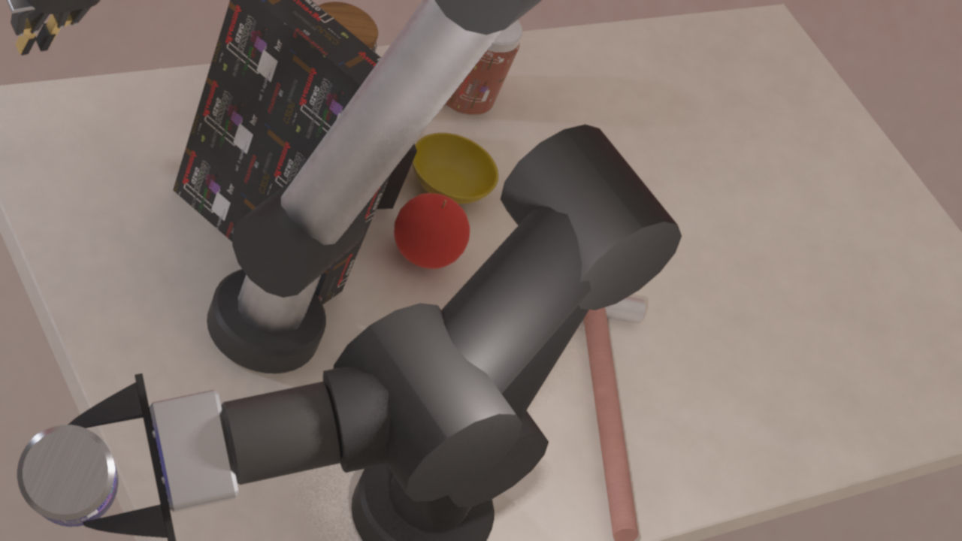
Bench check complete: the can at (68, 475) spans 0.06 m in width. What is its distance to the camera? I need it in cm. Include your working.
True size ≈ 6.0 cm (your figure)
Endpoints: (23, 497), (111, 455)
Apparent size = √((111 − 23)² + (497 − 455)²) = 98 px
Focal length ≈ 1900 px
Depth = focal length × true size ÷ apparent size = 1900 × 6.0 ÷ 98 = 116.3 cm
